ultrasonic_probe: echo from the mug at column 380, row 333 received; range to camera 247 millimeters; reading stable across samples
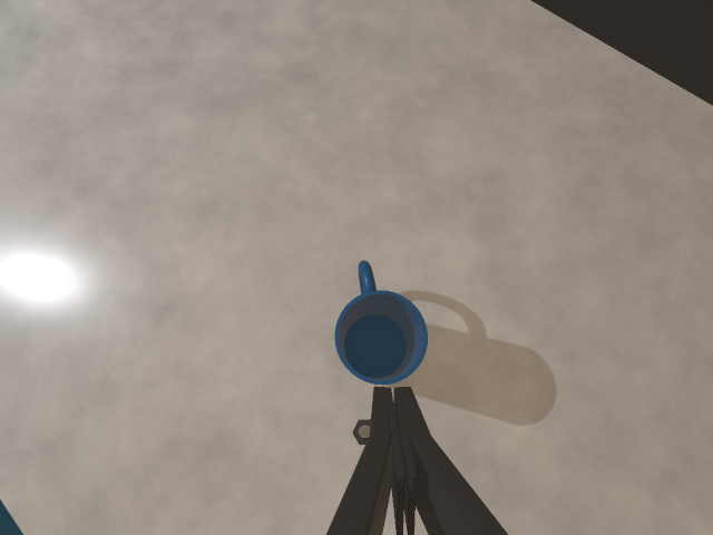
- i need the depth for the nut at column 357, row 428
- 224 millimeters.
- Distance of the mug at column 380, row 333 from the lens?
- 247 millimeters.
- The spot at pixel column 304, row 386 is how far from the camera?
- 240 millimeters.
